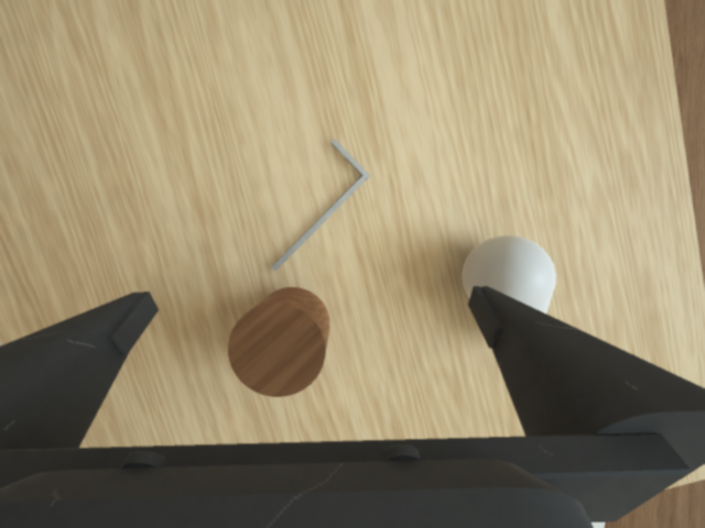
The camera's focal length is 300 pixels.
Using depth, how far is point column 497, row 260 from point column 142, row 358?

roughly 0.181 m

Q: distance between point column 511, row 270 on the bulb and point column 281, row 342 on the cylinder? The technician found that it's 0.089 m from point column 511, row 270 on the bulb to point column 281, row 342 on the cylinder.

0.089 m

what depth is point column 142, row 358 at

roughly 0.146 m

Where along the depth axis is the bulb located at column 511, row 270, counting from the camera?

roughly 0.112 m

